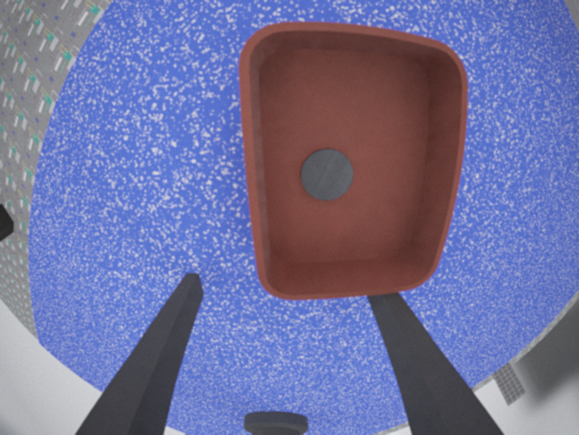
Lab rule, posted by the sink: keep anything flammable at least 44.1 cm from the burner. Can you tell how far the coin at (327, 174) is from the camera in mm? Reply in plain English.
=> The coin at (327, 174) sits about 103 millimeters away.
